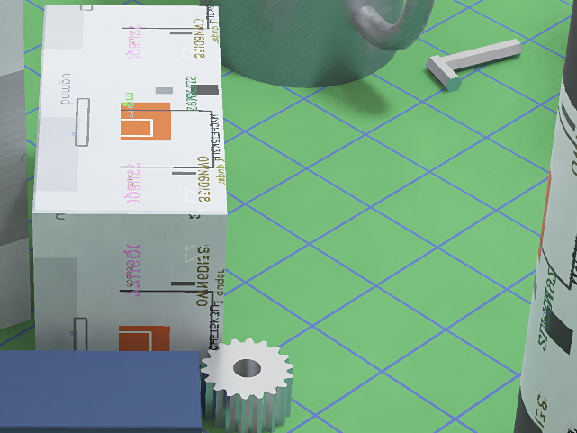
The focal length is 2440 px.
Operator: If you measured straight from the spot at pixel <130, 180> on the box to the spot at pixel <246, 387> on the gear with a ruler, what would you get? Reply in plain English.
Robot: 2.9 inches
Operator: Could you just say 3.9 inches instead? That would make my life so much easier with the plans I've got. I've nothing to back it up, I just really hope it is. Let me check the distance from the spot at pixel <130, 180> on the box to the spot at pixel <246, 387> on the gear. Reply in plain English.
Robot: That's roughly 2.9 inches.
